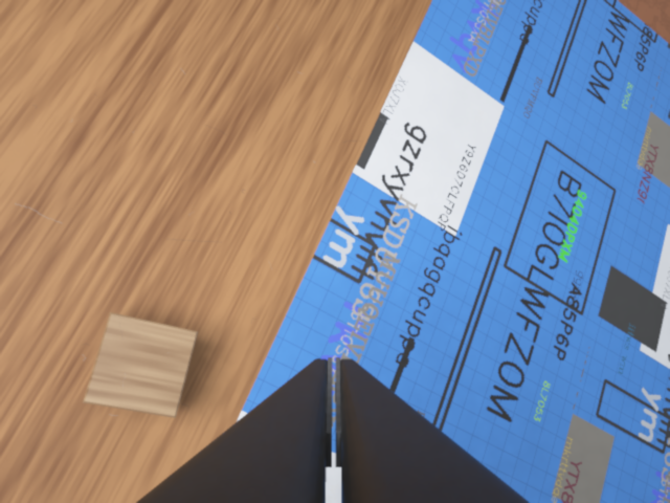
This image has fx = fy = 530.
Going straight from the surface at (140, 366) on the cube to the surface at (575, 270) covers 12 in.
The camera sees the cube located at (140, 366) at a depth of 9 in.
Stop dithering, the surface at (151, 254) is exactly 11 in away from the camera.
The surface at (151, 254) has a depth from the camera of 11 in.
